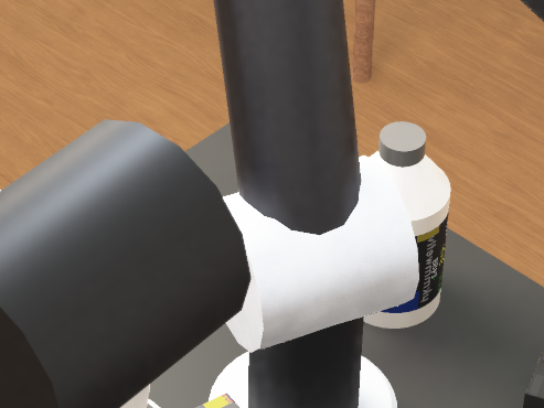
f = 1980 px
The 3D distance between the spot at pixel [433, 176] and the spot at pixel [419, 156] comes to 0.023 m.
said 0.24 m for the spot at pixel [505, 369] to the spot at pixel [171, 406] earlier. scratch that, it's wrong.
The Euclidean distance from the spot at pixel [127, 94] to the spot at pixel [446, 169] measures 0.476 m.
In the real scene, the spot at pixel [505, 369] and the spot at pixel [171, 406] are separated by 0.225 m, point to point.
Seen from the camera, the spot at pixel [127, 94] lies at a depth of 2.849 m.
